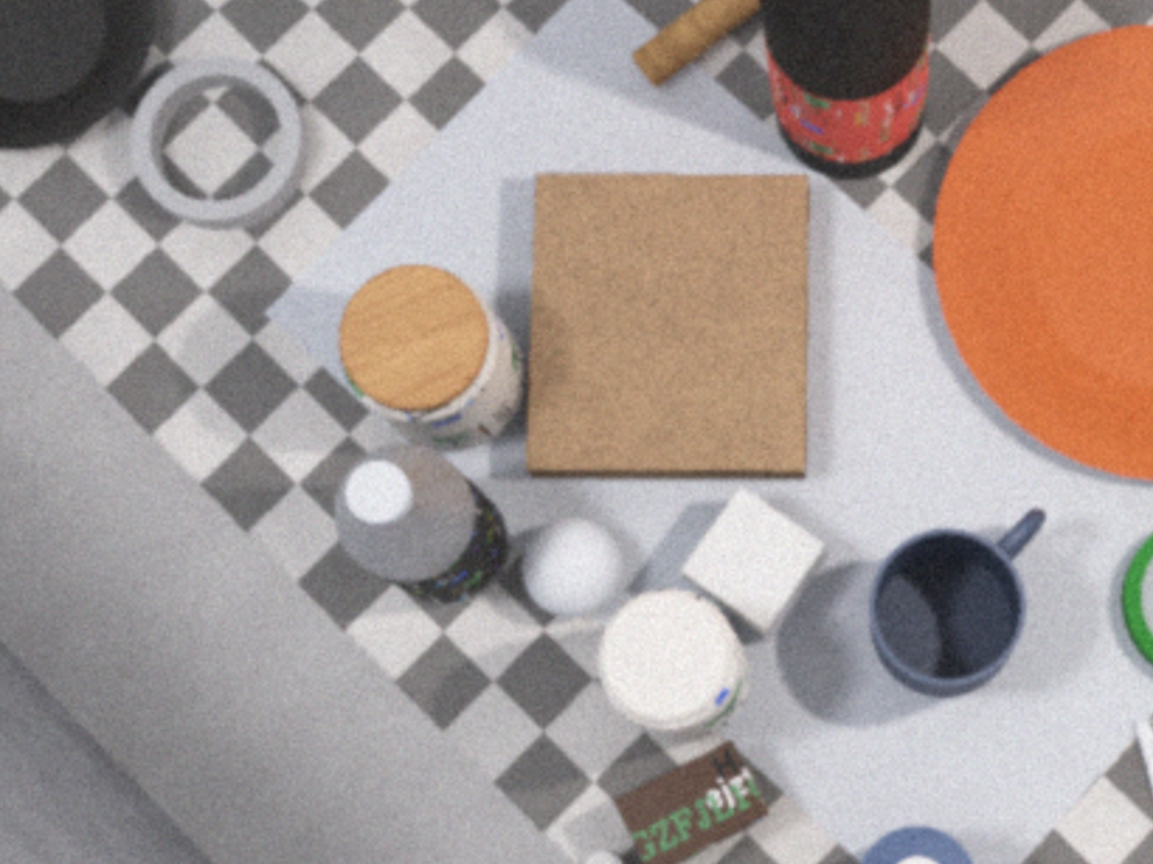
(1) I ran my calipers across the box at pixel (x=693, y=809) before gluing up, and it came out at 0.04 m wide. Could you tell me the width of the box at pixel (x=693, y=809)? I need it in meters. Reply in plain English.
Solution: For the box at pixel (x=693, y=809), the width is 0.04 m.
